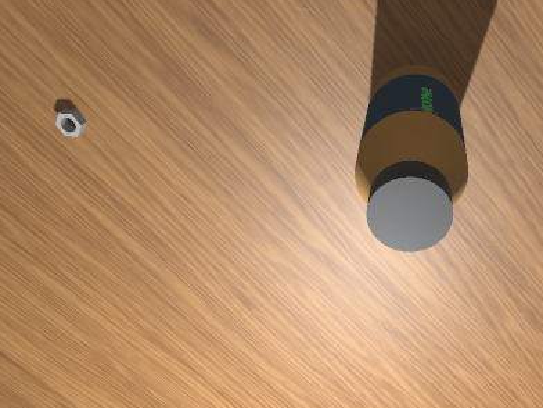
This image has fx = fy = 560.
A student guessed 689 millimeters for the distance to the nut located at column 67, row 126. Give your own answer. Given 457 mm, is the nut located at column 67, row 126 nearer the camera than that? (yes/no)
Yes

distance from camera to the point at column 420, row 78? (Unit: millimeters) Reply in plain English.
The point at column 420, row 78 sits about 252 mm away.

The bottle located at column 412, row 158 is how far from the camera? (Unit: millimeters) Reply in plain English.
Roughly 198 mm.

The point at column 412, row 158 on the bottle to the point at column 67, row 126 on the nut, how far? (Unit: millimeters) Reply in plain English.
It's about 209 mm.

